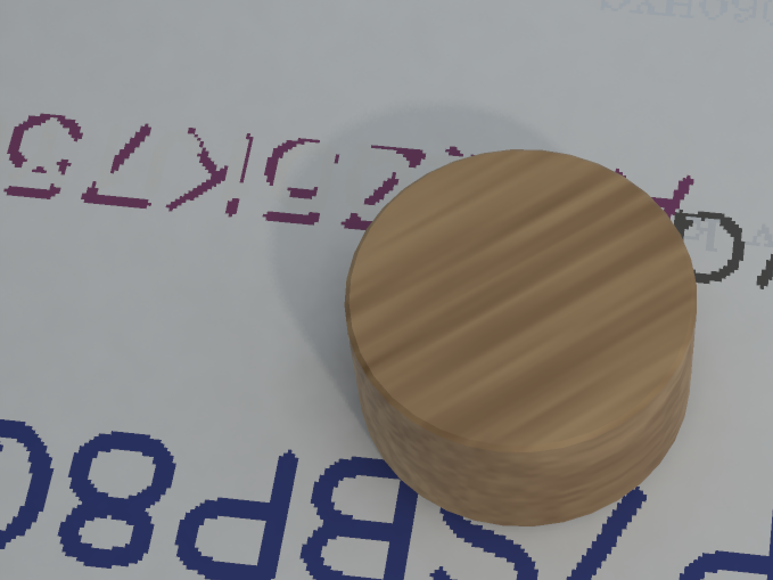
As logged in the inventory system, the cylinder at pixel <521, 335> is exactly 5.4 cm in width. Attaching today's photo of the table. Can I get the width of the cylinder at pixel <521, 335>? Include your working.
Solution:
Physical size = 5.4 cm (as stated)
No estimate is needed, so the answer is 5.4 cm.
